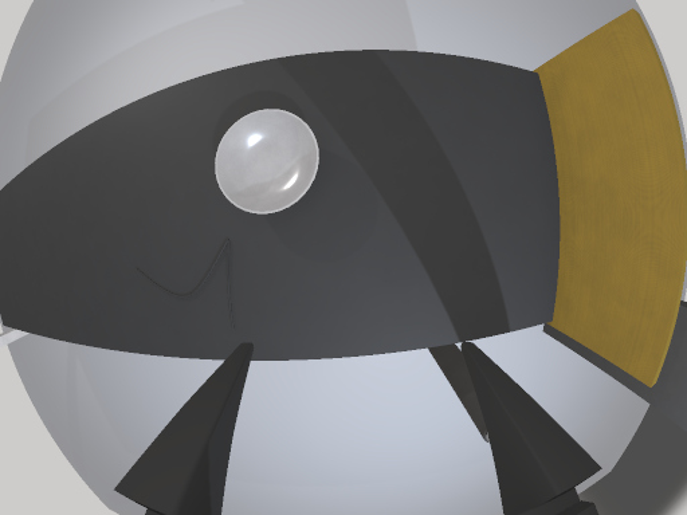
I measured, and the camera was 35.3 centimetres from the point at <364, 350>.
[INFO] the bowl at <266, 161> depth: 30.9 centimetres.
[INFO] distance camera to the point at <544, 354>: 111.6 centimetres.
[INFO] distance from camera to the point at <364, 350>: 35.3 centimetres.
